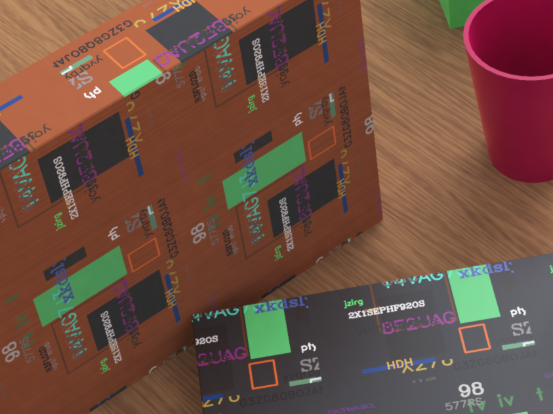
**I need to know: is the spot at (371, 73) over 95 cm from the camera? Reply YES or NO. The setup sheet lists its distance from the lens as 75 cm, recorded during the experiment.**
NO

